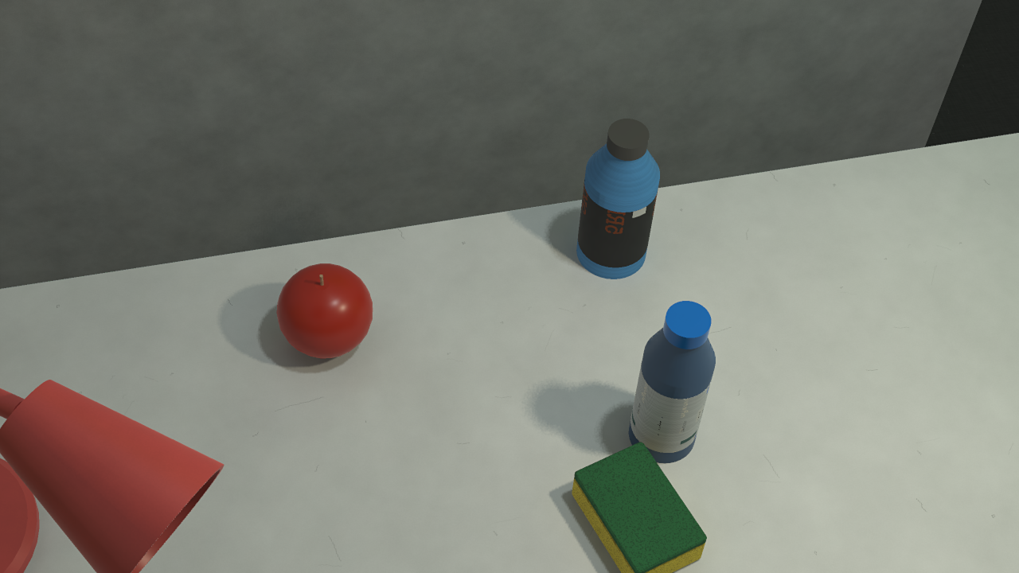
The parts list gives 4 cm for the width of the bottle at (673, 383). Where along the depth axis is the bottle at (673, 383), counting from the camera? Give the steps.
Real size = 4.0 cm (your figure)
Edges: (639, 373), (708, 390)
Apparent size = √((708 - 639)² + (390 - 373)²) = 71 px
Focal length ≈ 1440 px
Depth = focal length × real size / apparent size = 1440 × 4.0 / 71 = 81.1 cm
